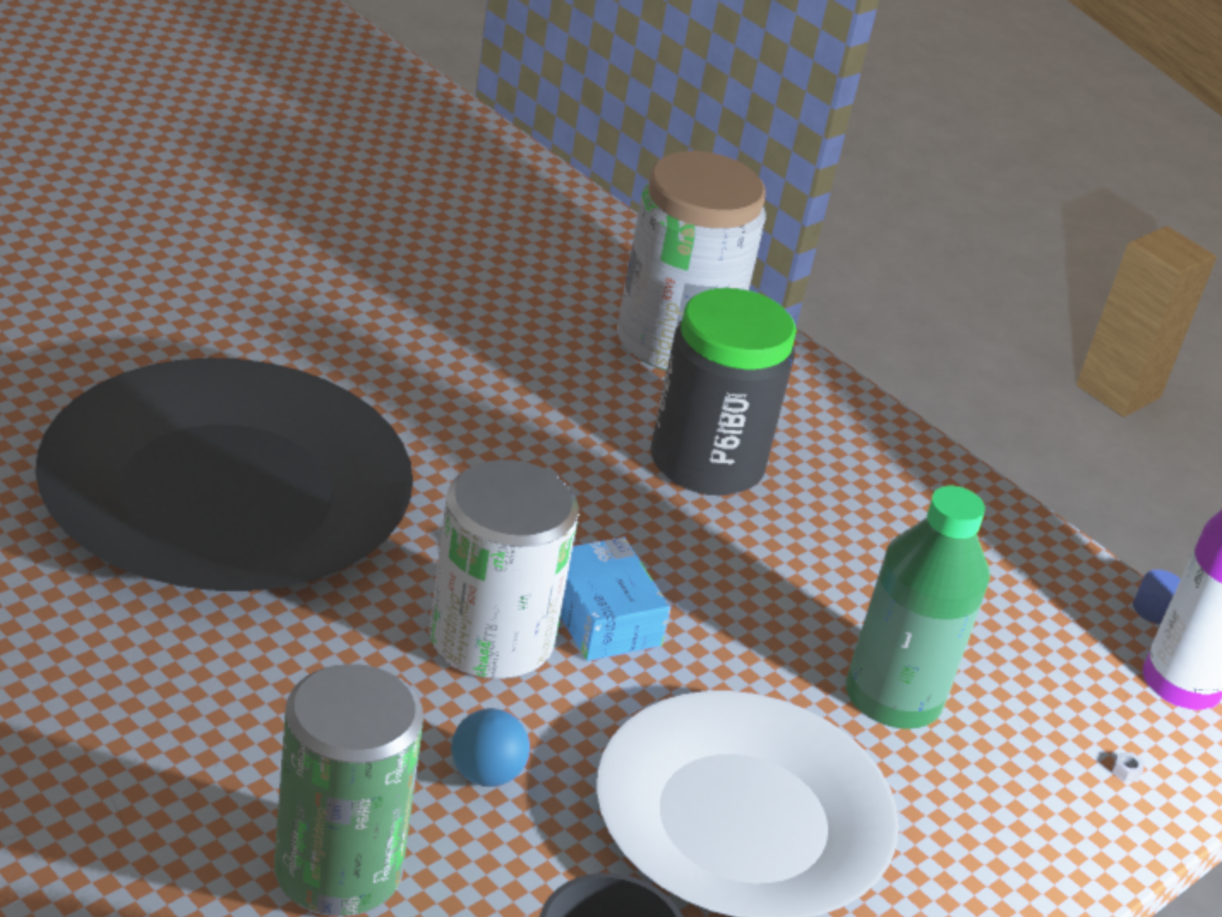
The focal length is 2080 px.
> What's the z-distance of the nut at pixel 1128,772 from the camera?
1227 millimetres
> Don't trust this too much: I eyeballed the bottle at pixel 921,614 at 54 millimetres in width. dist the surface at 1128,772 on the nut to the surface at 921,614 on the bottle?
167 millimetres
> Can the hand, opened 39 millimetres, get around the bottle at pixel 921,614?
No
